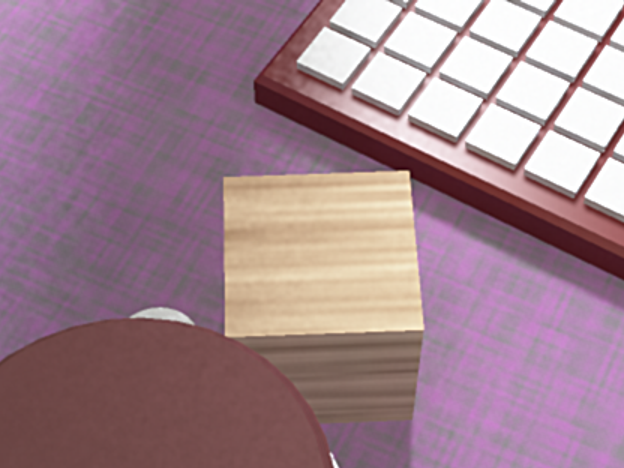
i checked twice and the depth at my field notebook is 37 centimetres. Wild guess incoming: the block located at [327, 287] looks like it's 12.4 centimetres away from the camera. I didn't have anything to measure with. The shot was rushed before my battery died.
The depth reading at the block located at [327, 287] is 33.1 centimetres.
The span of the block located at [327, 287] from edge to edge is 4.7 centimetres.
